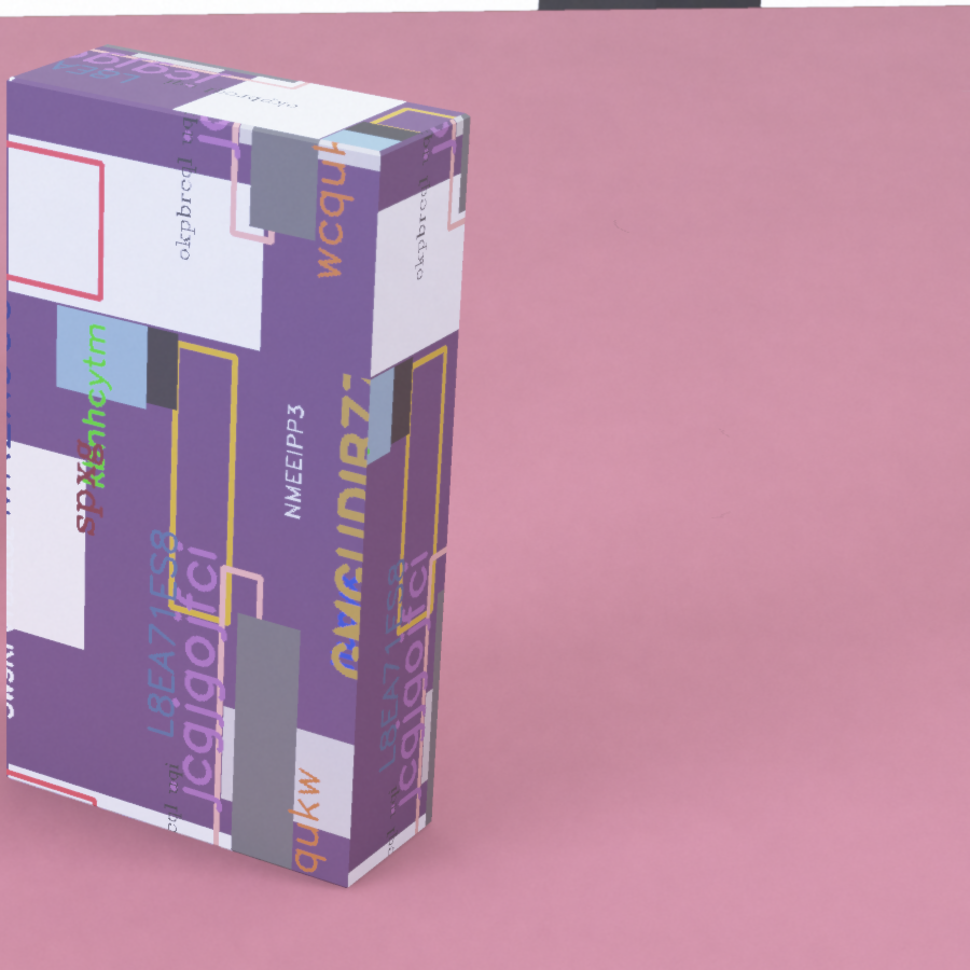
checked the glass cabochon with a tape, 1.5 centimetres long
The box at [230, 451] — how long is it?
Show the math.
Distance from the camera ≈ 71.9 cm
Edges: (197, 839), (240, 70)
Size in the image = √((240 − 197)² + (839 − 70)²) = 770 px
Focal length ≈ 3250 px
Actual size = distance from the camera × size in the image ÷ focal length = 71.9 × 770 ÷ 3250 = 17.0 cm
